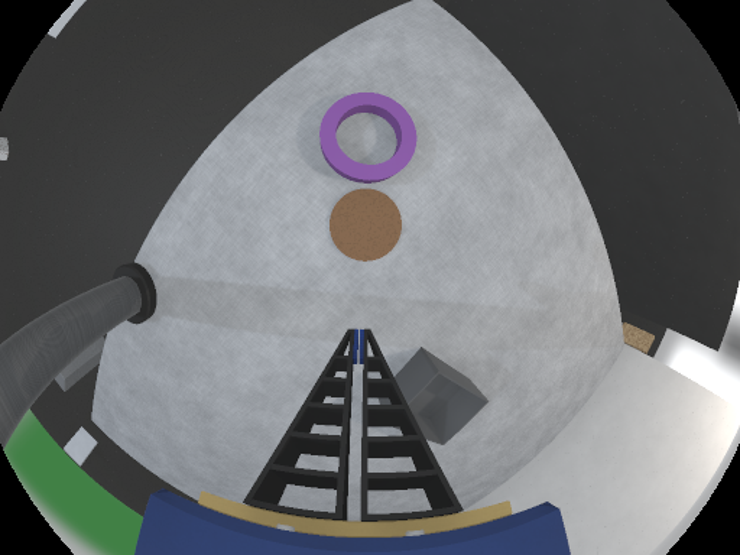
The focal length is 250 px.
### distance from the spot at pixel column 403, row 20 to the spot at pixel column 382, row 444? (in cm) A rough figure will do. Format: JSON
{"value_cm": 48}

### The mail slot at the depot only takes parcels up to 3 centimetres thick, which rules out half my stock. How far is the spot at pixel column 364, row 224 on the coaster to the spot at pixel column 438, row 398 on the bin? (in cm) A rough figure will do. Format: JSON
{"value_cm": 30}

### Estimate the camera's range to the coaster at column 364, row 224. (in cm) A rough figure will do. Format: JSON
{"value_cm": 30}

